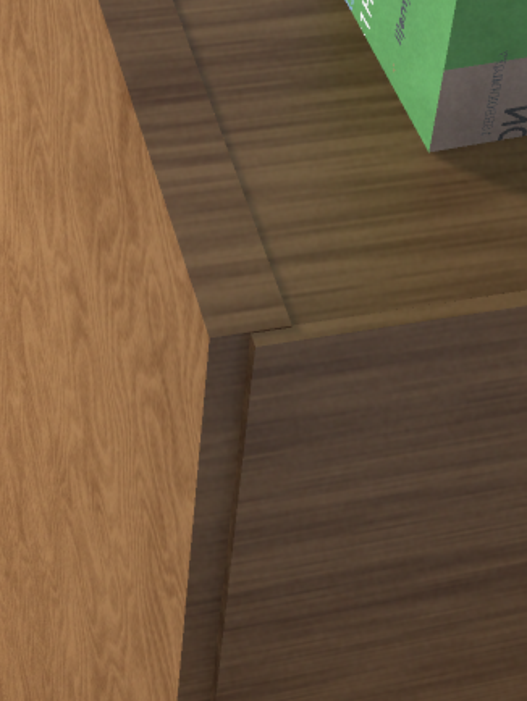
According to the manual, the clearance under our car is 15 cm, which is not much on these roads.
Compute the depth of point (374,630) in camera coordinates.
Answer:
about 49 cm
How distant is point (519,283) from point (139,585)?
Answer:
about 15 cm
